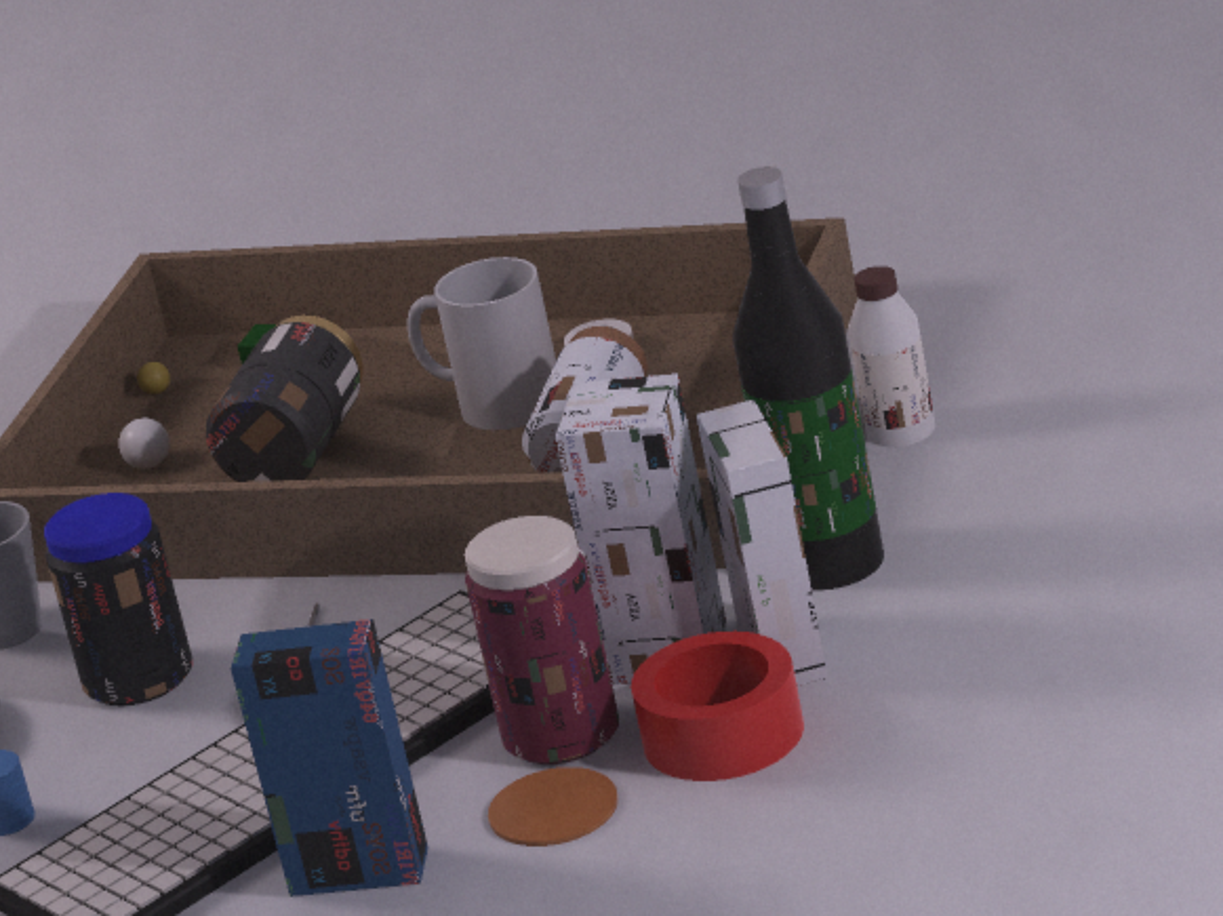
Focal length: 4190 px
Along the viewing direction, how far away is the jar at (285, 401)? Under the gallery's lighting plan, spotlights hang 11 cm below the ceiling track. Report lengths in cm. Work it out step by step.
Actual span ≈ 8.8 cm
Opposite edges: (238, 370), (334, 435)
Apparent span = √((334 − 238)² + (435 − 370)²) = 116 px
Depth = focal length × actual span / apparent span = 4190 × 8.8 / 116 = 317.9 cm
